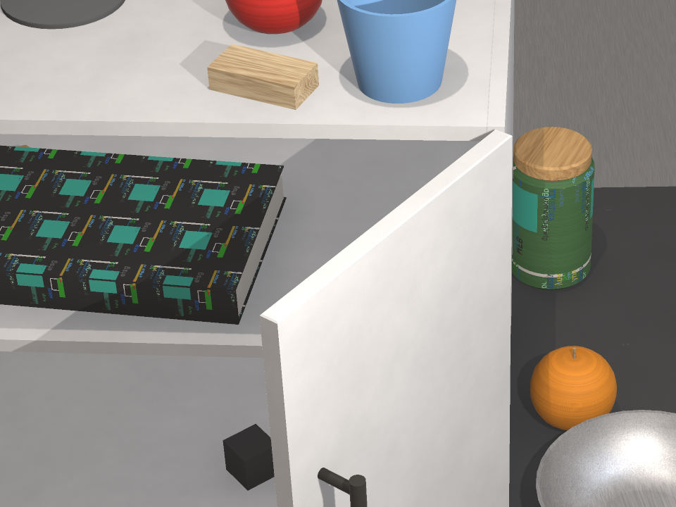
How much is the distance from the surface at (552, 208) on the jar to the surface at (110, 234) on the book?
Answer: 45 cm.
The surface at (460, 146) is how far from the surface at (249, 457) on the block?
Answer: 32 cm.
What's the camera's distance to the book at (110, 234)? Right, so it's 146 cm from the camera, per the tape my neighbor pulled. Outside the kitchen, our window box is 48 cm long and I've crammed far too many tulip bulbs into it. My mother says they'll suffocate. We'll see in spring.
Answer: 146 cm.
